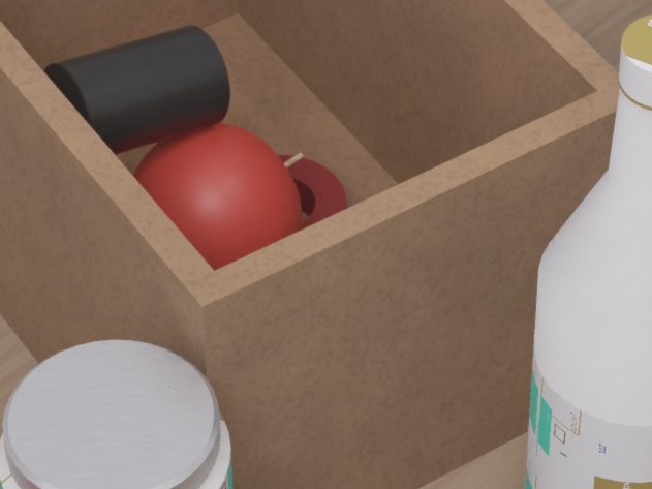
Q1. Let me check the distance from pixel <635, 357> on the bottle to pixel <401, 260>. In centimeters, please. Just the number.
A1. 12.6

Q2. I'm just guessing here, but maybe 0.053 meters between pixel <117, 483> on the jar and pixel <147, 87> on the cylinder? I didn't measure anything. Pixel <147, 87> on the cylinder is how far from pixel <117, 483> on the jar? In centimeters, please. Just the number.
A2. 21.7

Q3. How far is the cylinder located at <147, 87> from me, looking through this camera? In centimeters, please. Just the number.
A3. 124.5

